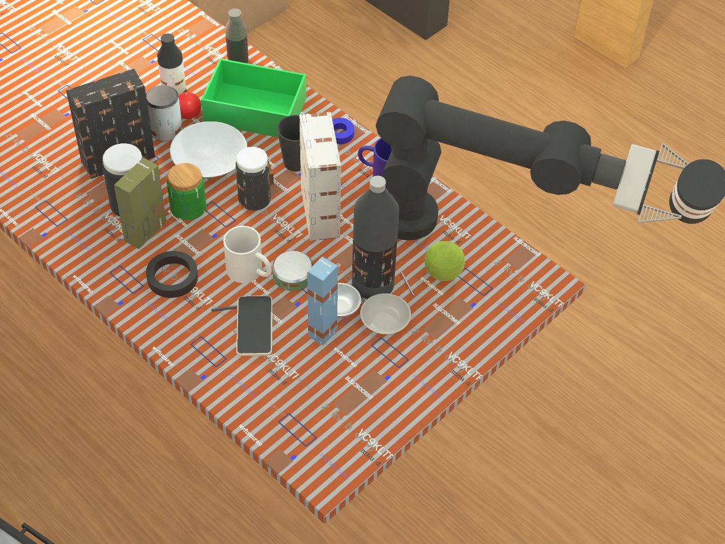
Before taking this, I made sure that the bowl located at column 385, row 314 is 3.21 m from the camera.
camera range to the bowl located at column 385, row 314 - 3.21 m
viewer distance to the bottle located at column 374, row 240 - 3.06 m
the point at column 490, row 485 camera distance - 4.14 m
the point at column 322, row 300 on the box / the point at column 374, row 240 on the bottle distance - 0.19 m
